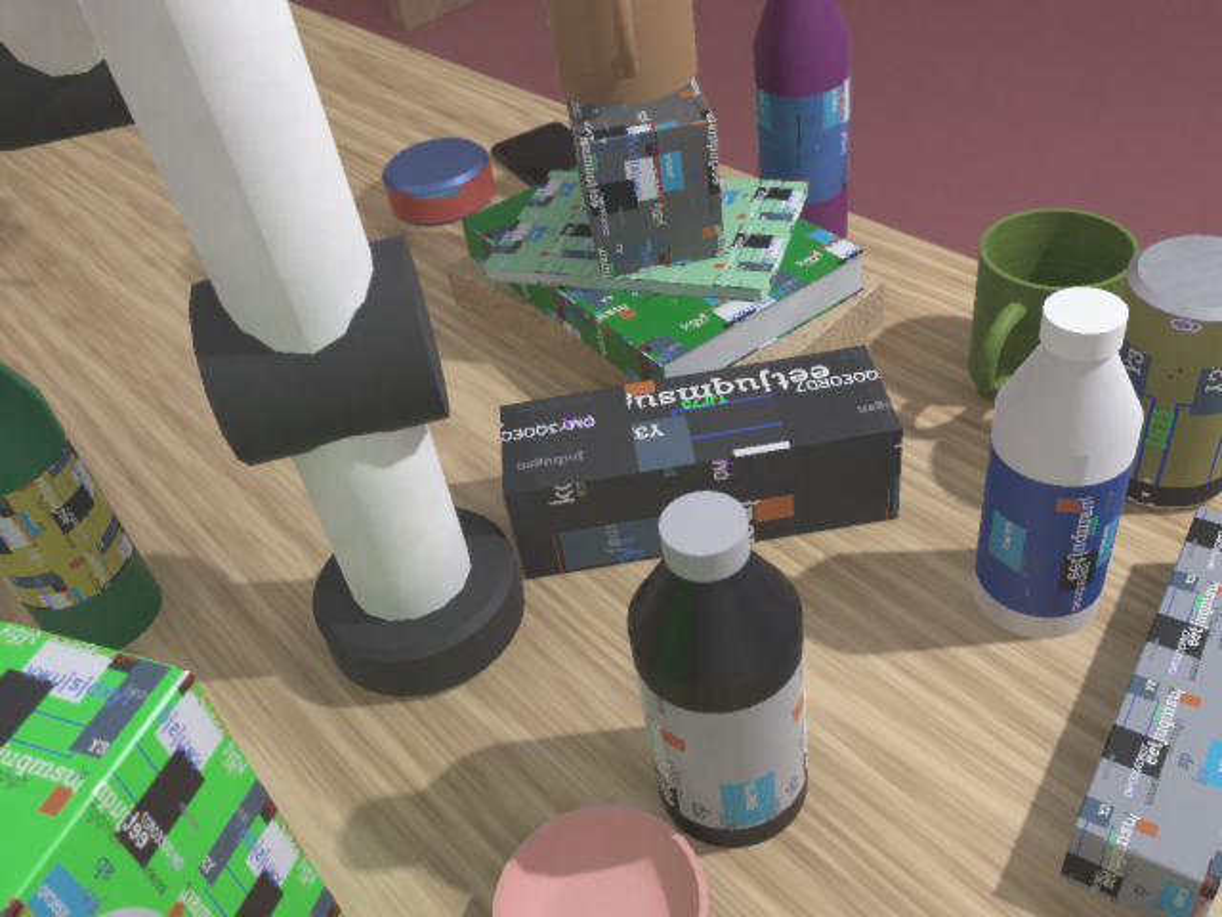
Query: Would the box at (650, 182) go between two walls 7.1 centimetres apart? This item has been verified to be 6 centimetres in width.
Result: yes
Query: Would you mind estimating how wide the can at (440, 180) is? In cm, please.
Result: 6.5 centimetres
